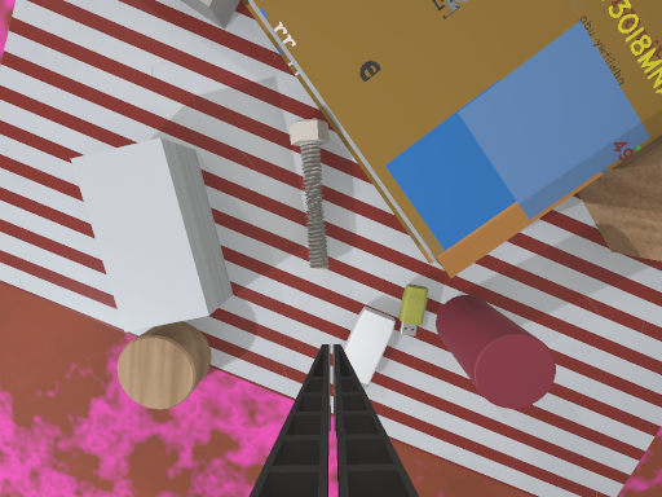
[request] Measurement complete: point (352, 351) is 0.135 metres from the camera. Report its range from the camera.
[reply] 0.135 metres
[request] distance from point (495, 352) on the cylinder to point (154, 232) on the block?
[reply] roughly 0.117 metres
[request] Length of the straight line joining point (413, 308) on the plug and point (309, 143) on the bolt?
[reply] roughly 0.077 metres
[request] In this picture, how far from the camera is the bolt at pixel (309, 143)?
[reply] roughly 0.119 metres
